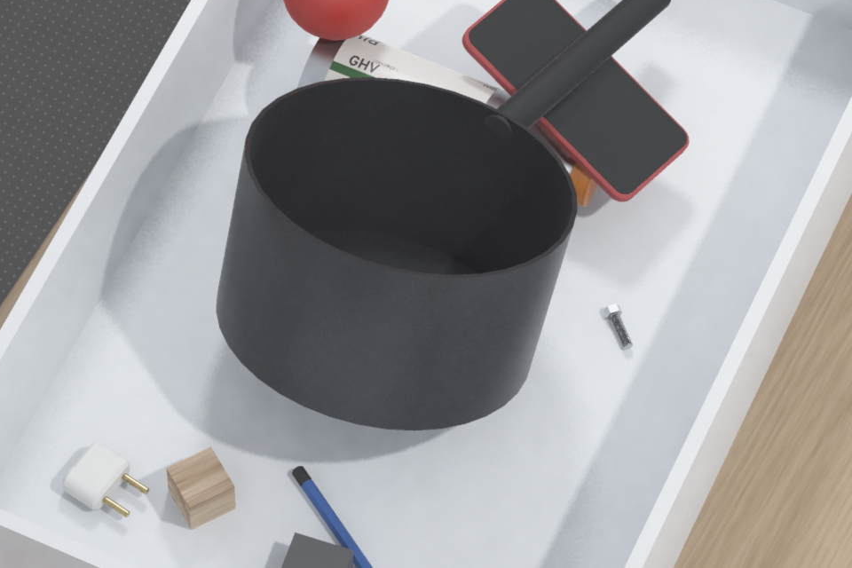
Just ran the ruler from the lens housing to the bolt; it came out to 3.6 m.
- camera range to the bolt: 3.6 m
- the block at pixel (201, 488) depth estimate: 3.5 m
